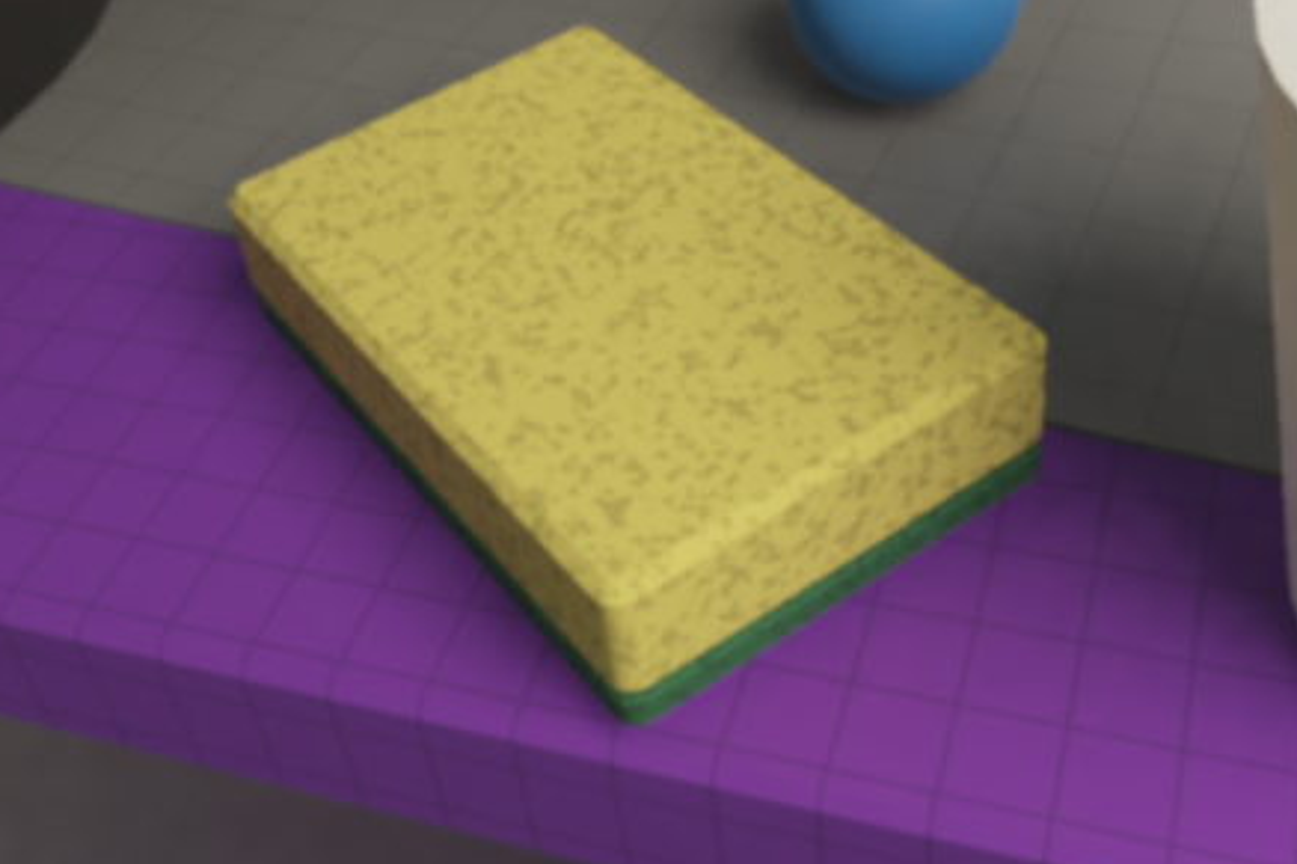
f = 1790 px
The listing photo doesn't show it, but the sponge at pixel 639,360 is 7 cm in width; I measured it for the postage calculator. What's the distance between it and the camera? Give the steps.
Real size ≈ 7.0 cm, as given
Endpoints: (435, 508), (812, 178)
Apparent size = √((812 − 435)² + (508 − 178)²) = 501 px
Depth = focal length × real size / apparent size = 1790 × 7.0 / 501 = 25.0 cm
